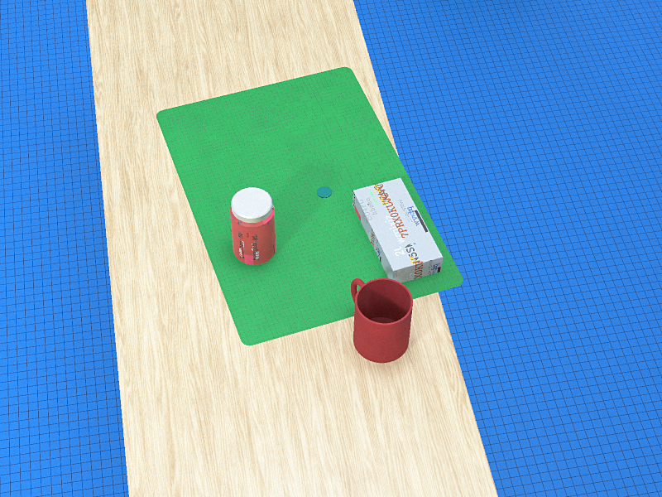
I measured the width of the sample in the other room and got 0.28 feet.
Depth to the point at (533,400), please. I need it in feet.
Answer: 8.7 feet
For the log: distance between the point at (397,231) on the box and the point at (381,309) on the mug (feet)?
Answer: 0.5 feet
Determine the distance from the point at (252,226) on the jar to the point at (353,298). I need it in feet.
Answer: 0.6 feet
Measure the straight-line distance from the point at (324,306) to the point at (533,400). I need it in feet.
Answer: 2.7 feet
